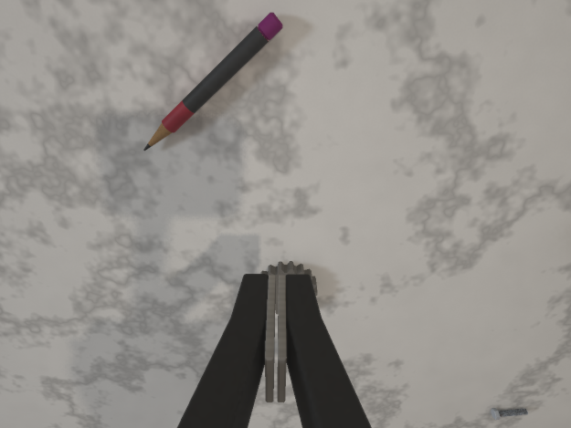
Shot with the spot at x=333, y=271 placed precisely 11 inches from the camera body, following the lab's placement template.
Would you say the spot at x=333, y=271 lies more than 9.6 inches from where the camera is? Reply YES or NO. YES
